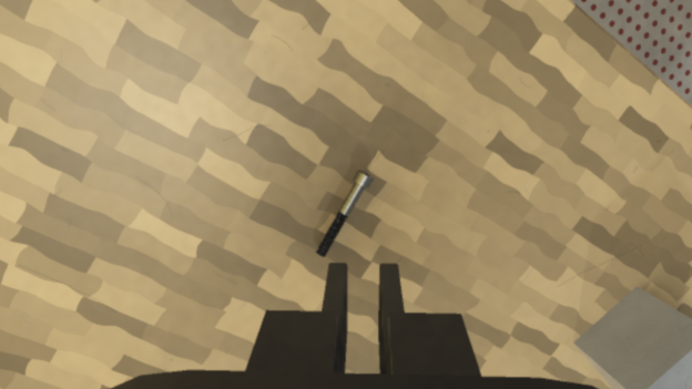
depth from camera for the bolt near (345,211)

approximately 205 mm

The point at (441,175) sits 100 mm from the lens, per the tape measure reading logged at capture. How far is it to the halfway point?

50 mm

